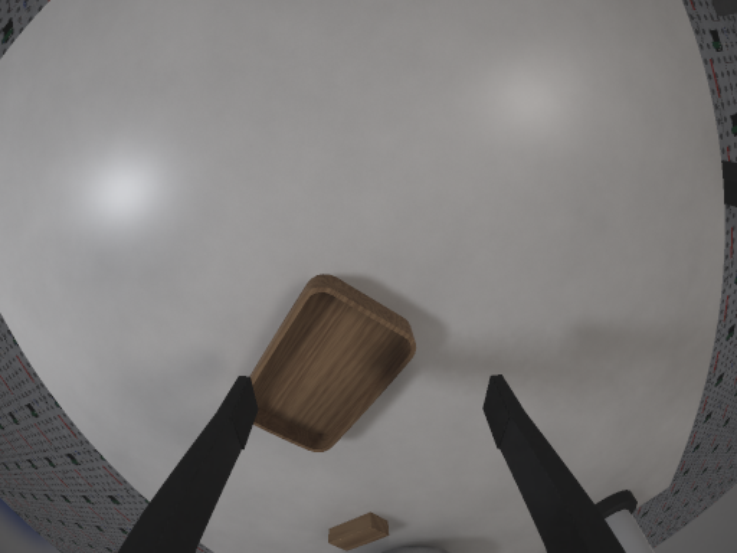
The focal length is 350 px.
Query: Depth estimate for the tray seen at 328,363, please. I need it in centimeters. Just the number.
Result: 19.1
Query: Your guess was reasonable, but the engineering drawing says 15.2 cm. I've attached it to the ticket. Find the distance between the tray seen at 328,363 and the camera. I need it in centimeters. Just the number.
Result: 15.2
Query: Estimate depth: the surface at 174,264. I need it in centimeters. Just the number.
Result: 13.6
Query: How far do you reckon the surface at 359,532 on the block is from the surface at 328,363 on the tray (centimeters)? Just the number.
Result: 13.8
